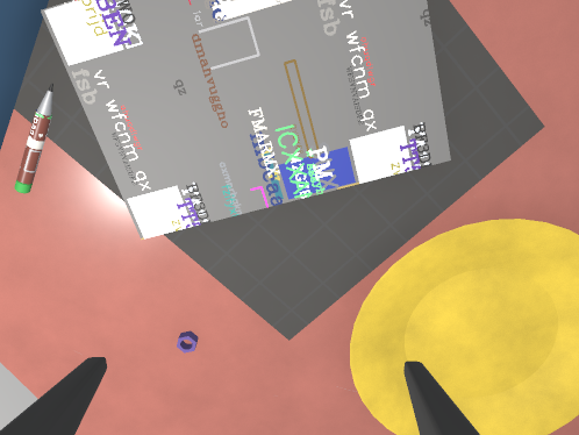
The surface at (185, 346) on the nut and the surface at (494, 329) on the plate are 276 millimeters apart.
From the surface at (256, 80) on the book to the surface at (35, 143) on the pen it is 169 millimeters.
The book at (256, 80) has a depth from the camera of 309 millimeters.
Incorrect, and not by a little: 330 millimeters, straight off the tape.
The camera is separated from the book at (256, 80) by 330 millimeters.
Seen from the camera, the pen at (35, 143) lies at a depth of 360 millimeters.
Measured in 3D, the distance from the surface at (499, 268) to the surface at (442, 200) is 84 millimeters.
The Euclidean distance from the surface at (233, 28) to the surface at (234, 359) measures 297 millimeters.
